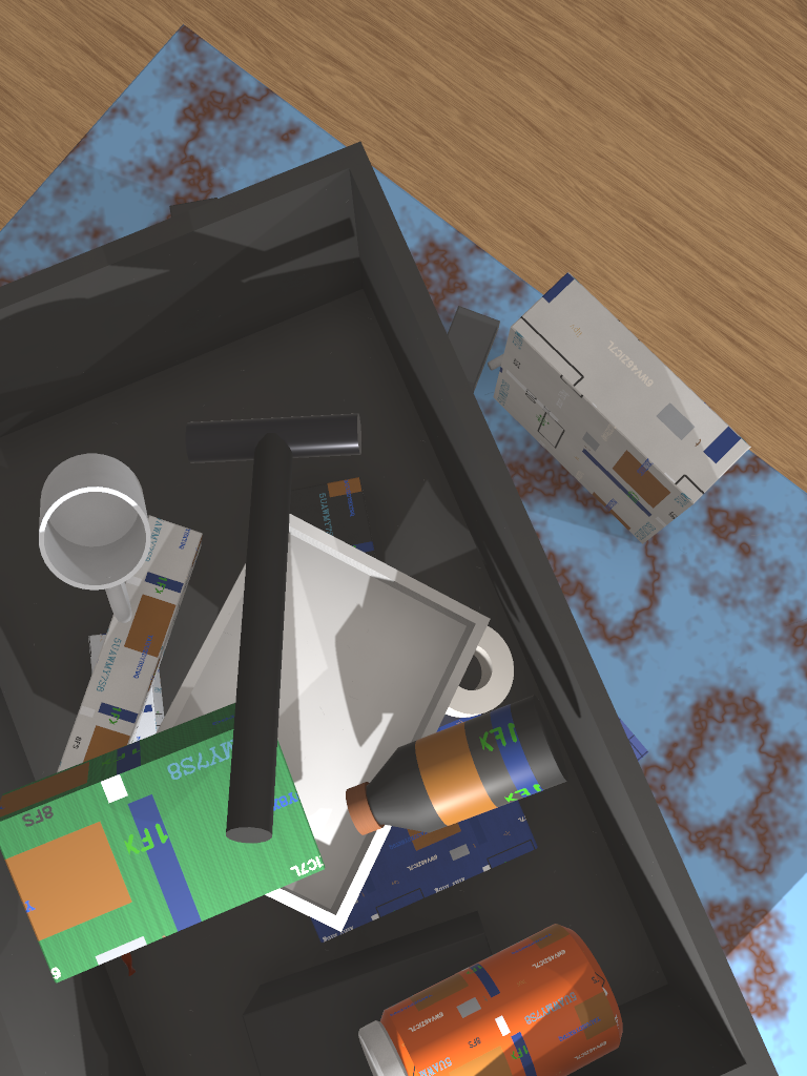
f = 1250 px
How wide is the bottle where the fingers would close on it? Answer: 5.4 cm
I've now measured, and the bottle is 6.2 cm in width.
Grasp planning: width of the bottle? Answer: 6.2 cm
